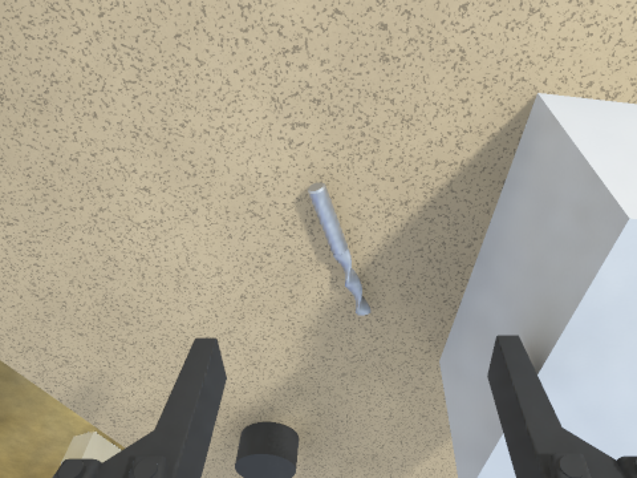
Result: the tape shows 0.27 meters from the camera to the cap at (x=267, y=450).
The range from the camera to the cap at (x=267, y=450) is 0.27 meters.
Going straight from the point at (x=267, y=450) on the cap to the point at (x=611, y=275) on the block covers 0.216 meters.
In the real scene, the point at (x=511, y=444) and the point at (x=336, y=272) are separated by 0.102 meters, point to point.
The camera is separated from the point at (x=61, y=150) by 0.178 meters.
